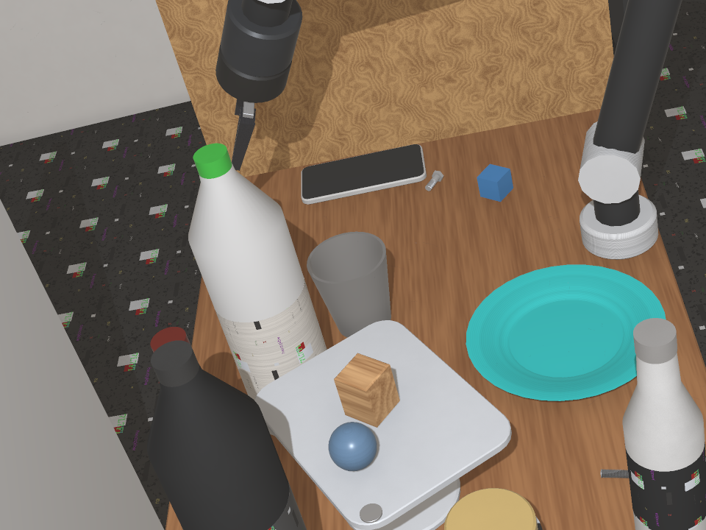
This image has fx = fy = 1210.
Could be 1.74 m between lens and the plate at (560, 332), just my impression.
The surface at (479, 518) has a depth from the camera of 0.94 m.
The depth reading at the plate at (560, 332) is 1.22 m.
